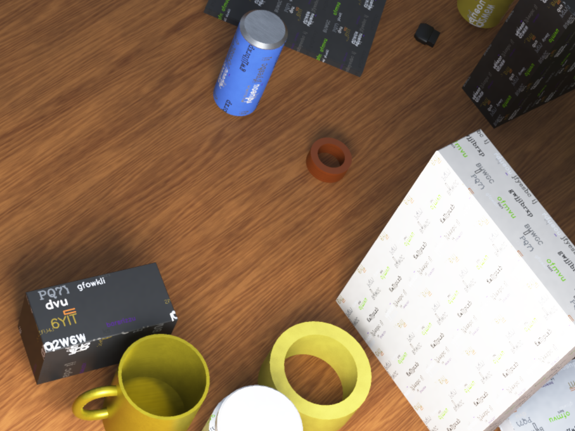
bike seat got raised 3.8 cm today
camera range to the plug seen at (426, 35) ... 161.5 cm
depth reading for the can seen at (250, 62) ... 139.9 cm
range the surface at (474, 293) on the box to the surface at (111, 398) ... 34.8 cm
